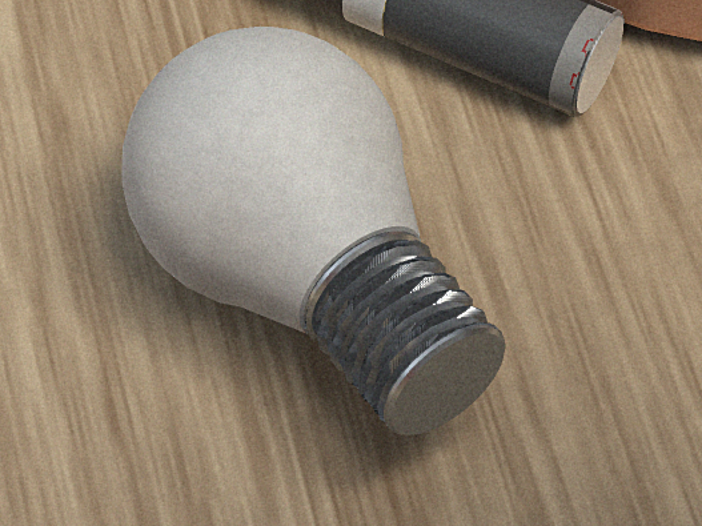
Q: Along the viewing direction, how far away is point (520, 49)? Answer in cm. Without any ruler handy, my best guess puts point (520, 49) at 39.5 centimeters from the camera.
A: 39.6 centimeters
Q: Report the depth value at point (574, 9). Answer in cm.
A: 39.6 centimeters
